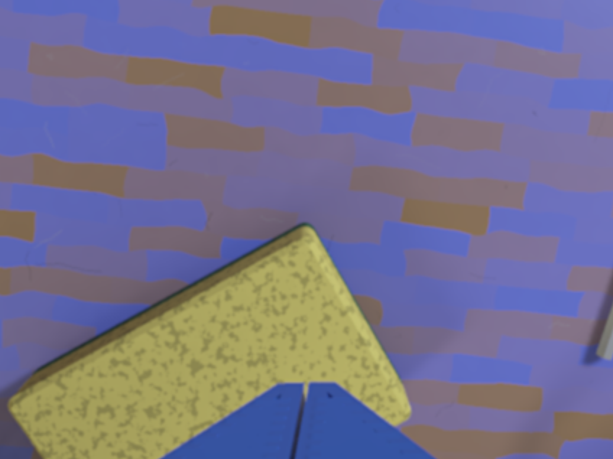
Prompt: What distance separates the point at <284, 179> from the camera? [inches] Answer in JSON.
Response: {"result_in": 9.3}

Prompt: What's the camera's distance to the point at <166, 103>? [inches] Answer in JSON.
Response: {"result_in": 9}

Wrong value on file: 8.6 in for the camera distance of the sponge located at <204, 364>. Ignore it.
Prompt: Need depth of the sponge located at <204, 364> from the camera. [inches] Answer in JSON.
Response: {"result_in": 8.8}

